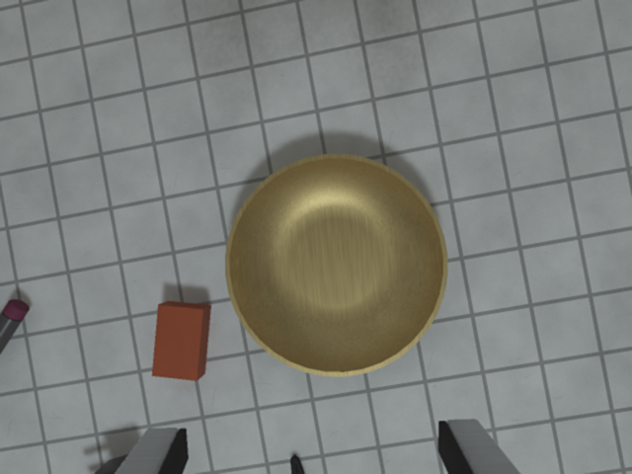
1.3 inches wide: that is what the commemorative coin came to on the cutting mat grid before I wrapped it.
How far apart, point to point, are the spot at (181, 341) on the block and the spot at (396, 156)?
Approx. 7.7 inches.

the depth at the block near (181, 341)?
Approx. 12.9 inches.

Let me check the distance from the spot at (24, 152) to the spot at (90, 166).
Approx. 2 inches.

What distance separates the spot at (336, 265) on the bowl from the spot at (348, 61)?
Approx. 5.6 inches.

